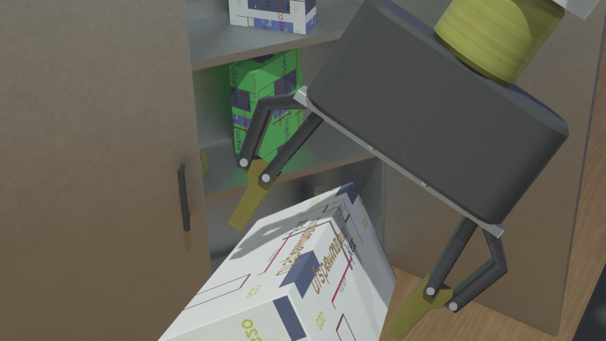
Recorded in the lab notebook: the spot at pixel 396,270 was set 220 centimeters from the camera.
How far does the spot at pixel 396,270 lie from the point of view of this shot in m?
2.2 metres
